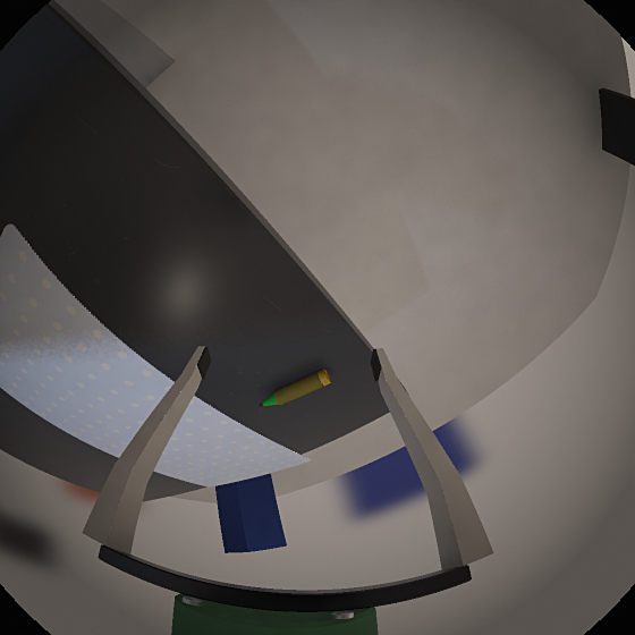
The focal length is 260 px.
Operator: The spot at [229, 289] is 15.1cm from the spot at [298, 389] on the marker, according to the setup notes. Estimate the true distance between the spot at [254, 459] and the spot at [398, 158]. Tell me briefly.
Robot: 125.6cm
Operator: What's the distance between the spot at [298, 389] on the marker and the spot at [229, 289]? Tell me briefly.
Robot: Straight line: 15.1cm.
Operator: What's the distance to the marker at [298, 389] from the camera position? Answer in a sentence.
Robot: The depth is 29.5cm.
